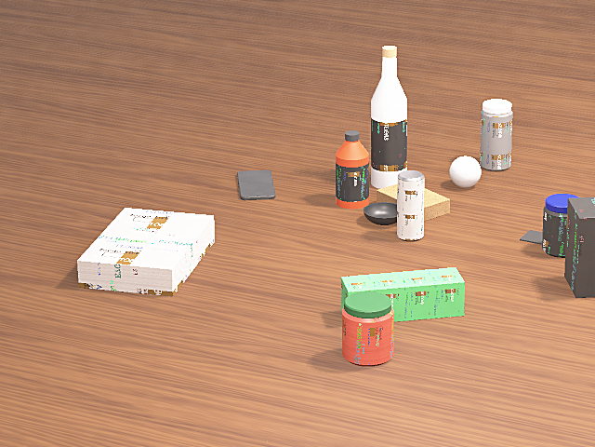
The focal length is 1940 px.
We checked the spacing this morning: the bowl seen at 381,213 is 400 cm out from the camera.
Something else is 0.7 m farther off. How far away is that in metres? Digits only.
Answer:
4.7
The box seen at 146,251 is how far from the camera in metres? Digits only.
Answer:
3.71
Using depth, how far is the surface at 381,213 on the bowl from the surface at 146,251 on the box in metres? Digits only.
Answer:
0.55
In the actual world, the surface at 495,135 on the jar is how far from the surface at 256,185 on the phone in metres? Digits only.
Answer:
0.53
